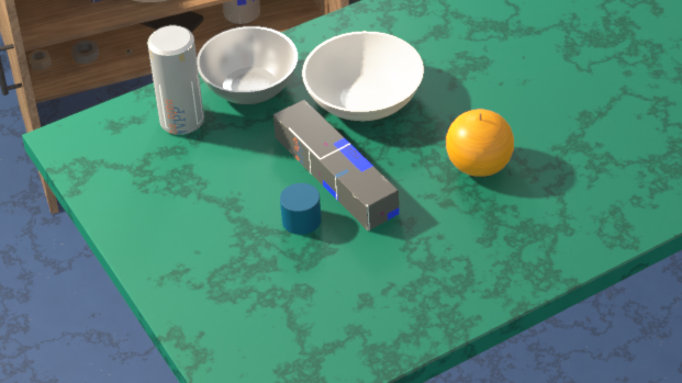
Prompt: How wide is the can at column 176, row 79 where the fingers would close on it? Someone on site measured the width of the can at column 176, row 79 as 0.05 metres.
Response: 0.05 metres

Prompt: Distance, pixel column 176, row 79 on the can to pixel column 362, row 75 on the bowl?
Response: 0.25 metres

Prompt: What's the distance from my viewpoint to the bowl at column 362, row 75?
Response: 2.21 metres

